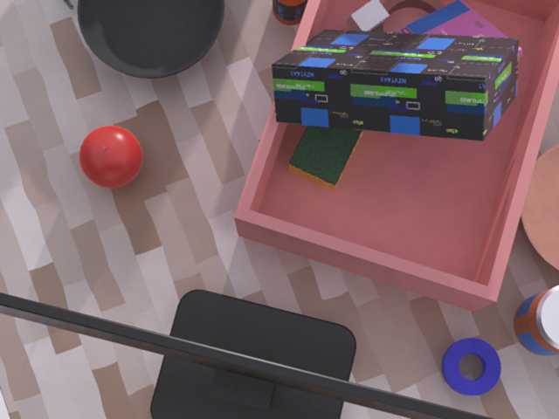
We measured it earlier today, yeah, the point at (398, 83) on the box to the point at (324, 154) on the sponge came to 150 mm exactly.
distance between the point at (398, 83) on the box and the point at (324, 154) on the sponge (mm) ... 150
